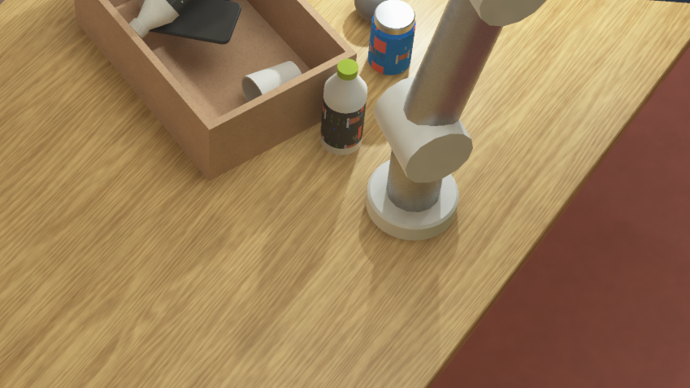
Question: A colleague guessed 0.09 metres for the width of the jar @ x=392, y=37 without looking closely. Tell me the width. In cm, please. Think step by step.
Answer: Depth ≈ 262.2 cm
Edges: (370, 34), (413, 40)
Span in the image = sqrt((413 - 370)^2 + (40 - 34)^2) = 43 px
Focal length ≈ 1740 px
Physical span = depth * span in the image / focal length = 262.2 * 43 / 1740 = 6.5 cm
